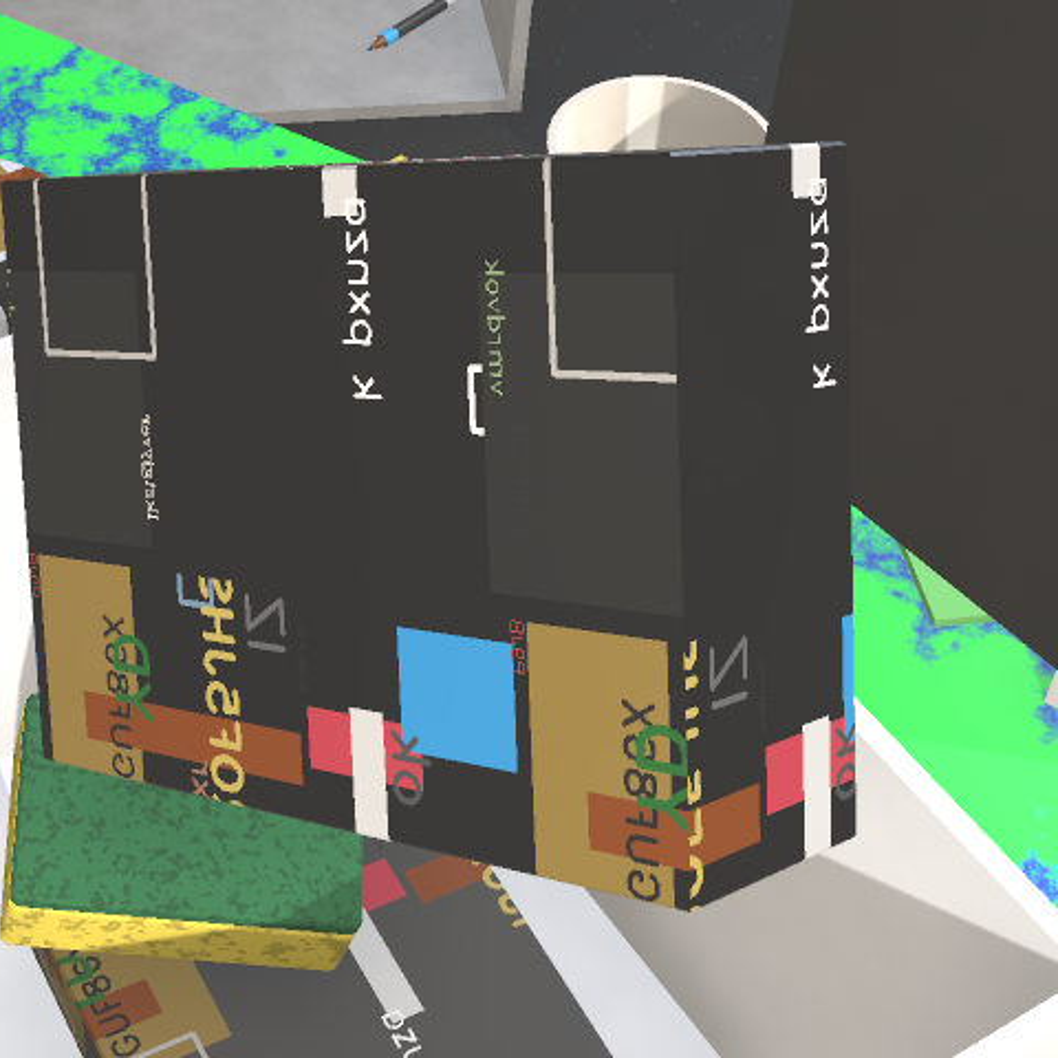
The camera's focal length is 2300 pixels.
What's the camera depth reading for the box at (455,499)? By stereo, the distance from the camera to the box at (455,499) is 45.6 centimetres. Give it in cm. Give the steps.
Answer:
Distance = 45.6 cm (given)
Answer: 45.6 cm
